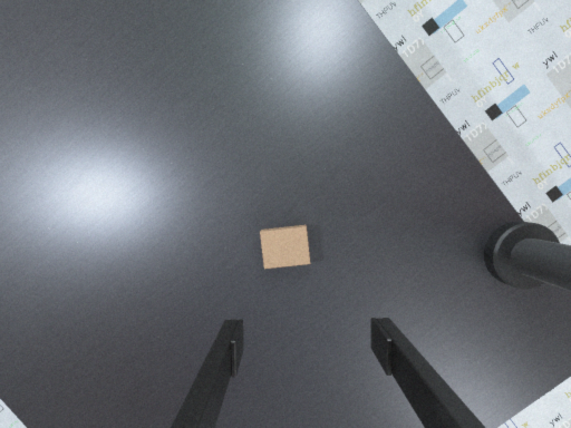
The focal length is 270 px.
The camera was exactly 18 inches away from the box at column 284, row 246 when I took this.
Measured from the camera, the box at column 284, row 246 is 18 inches away.
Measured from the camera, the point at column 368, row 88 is 18.2 inches away.
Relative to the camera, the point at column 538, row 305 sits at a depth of 19.2 inches.
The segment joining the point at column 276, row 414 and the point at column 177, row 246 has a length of 14.5 inches.
